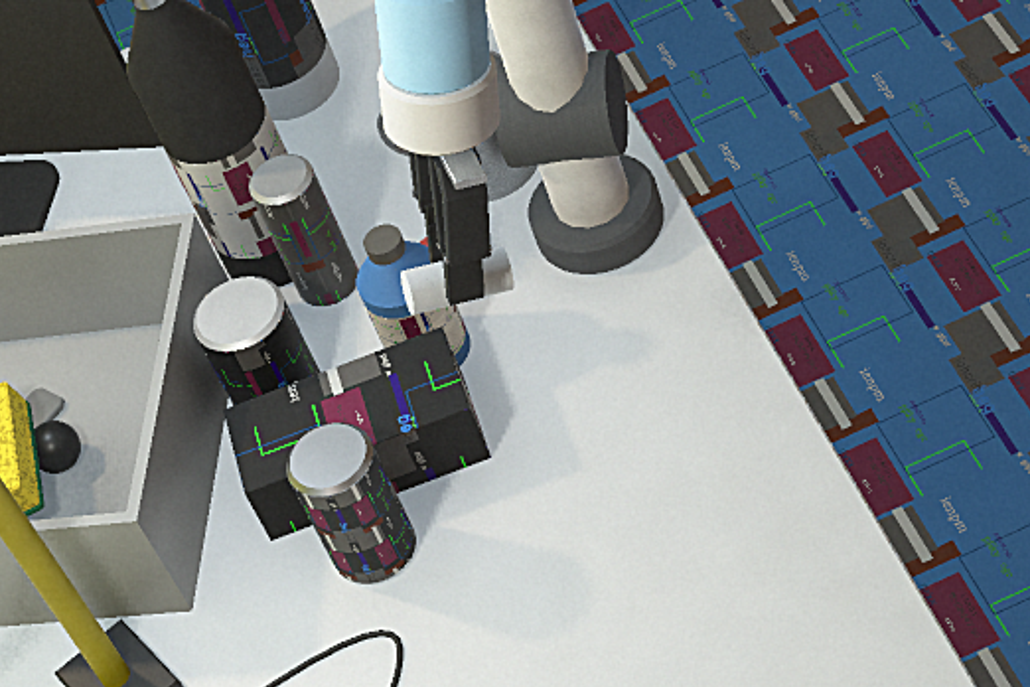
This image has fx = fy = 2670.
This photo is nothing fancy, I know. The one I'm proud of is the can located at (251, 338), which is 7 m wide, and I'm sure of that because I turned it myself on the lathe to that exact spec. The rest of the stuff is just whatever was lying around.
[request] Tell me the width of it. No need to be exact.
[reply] 7 m can't be right. It looks like about 7 centimeters.
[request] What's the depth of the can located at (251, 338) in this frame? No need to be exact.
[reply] 204 centimeters
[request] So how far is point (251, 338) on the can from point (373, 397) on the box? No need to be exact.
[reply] 10 centimeters
